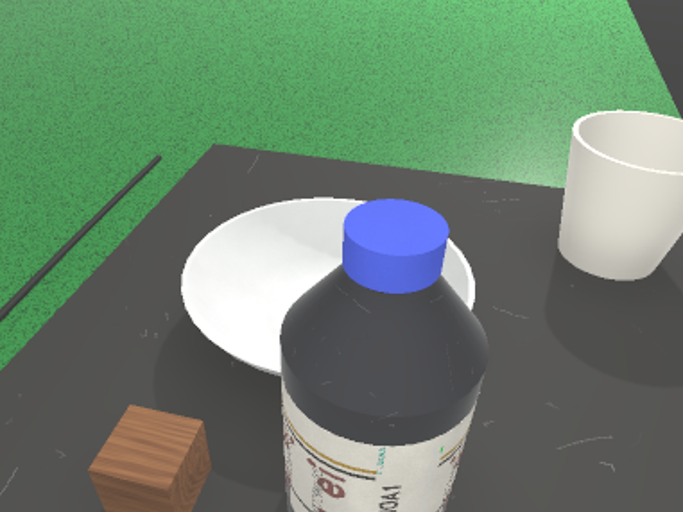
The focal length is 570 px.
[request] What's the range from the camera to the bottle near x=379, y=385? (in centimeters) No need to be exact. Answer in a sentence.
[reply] The camera is separated from the bottle near x=379, y=385 by 16 cm.
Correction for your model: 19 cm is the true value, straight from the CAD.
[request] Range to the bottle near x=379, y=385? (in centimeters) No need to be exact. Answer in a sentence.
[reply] The bottle near x=379, y=385 has a depth from the camera of 19 cm.
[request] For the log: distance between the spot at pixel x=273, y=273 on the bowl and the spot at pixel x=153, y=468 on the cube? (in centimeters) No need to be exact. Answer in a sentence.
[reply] In the real scene, the spot at pixel x=273, y=273 on the bowl and the spot at pixel x=153, y=468 on the cube are separated by 20 cm, point to point.
